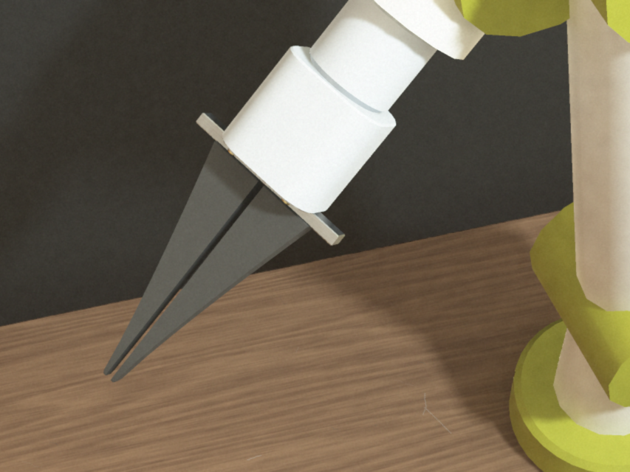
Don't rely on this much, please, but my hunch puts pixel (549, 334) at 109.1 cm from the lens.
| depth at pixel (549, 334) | 112.9 cm |
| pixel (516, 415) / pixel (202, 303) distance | 33.3 cm |
